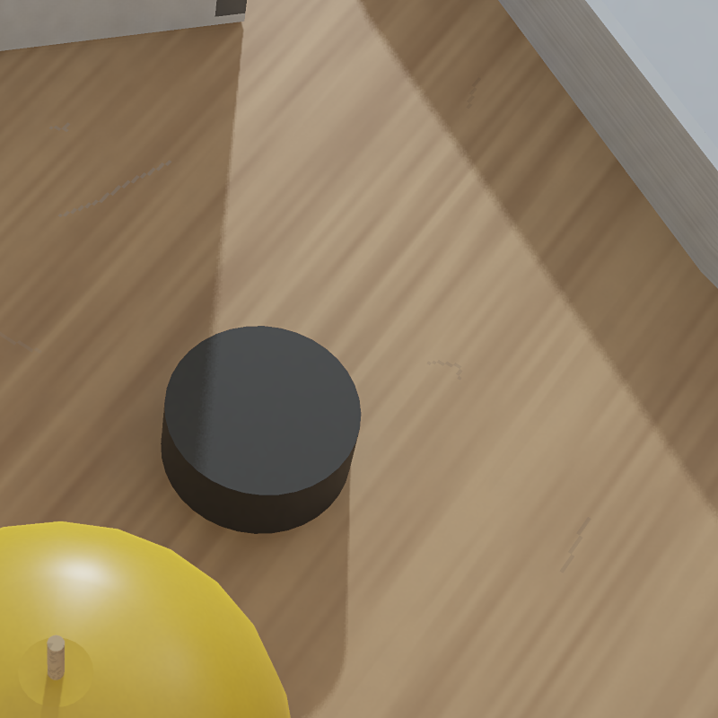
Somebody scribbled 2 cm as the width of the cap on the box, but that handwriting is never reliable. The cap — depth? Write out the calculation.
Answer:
Real size: about 3.7 cm
Opposite edges: (163, 417), (355, 442)
Size in the image = sqrt((355 - 163)^2 + (442 - 417)^2) = 194 px
Focal length: about 2060 px
Distance from the camera = focal length * real size / size in the image = 2060 * 3.7 / 194 = 39.3 cm
